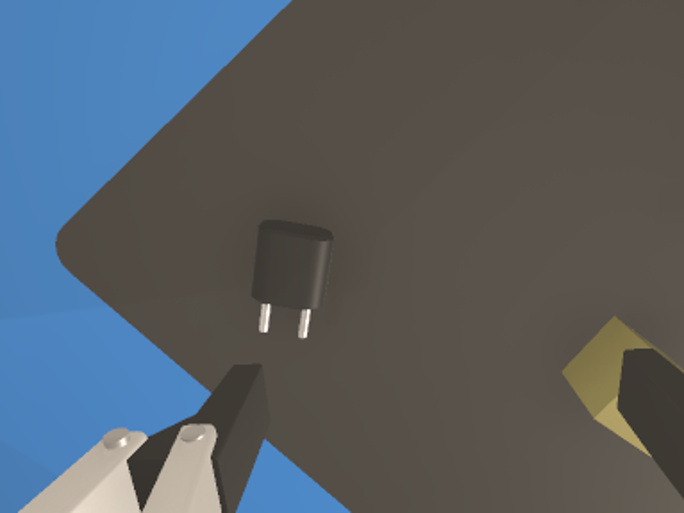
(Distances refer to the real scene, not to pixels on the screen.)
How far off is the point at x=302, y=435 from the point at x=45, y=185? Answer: Approx. 6.9 inches.
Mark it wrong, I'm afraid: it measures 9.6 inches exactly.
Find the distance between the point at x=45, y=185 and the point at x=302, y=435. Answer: 9.6 inches.
